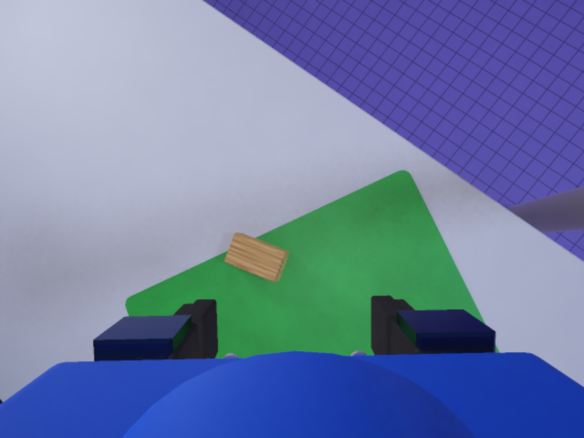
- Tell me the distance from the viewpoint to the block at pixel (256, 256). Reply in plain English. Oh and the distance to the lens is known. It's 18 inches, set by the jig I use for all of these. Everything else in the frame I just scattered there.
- Depth: 18 inches.
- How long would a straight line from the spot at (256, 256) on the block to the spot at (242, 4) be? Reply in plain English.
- I get 52.9 inches.
